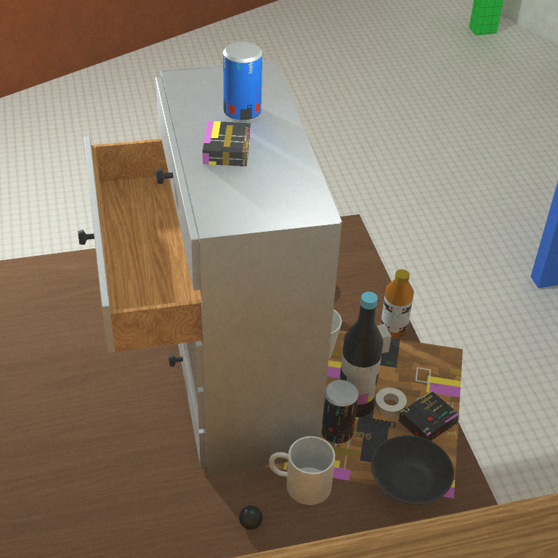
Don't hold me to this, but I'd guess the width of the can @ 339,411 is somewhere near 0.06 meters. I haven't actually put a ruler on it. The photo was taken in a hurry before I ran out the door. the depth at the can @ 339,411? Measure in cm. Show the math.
Physical size ≈ 6.1 cm
Edges: (323, 410), (355, 413)
Size in pixels = √((355 − 323)² + (413 − 410)²) = 32 px
Focal length ≈ 960 px
Distance from the camera = focal length × physical size ÷ size in pixels = 960 × 6.1 ÷ 32 = 183.0 cm
